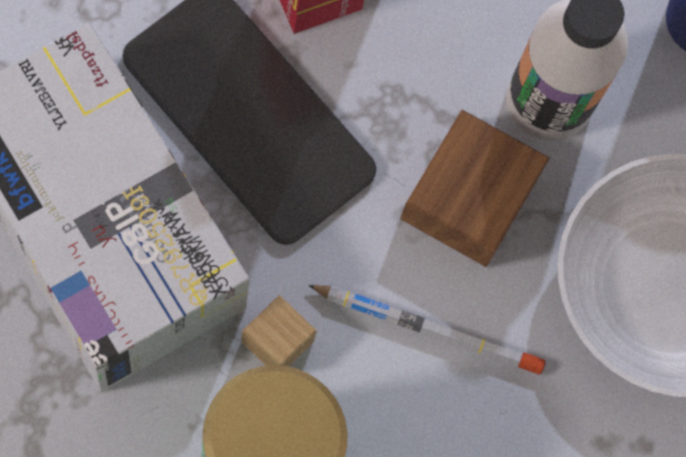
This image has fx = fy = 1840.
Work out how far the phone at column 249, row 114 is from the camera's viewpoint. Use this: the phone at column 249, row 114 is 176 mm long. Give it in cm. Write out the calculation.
Physical size = 17.6 cm (your figure)
Edge pixels: (165, 14), (334, 212)
Size in pixels = √((334 − 165)² + (212 − 14)²) = 260 px
Distance from the camera = focal length × physical size / size in pixels = 1840 × 17.6 / 260 = 124.6 cm
